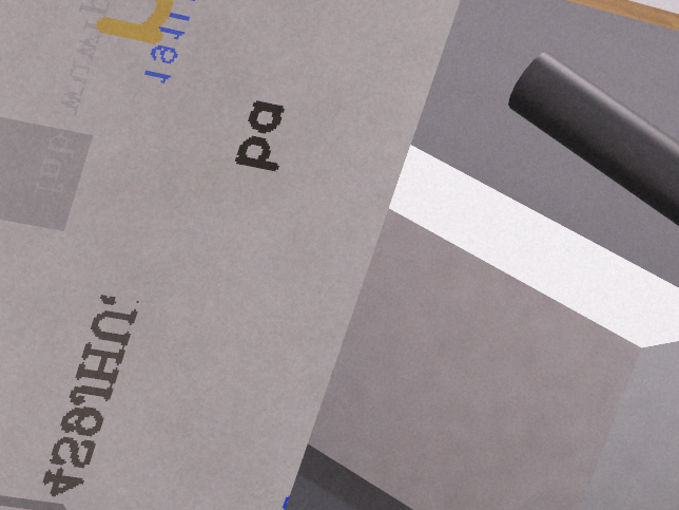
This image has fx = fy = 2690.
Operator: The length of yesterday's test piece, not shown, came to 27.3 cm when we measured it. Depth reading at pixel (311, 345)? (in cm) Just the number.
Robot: 34.9
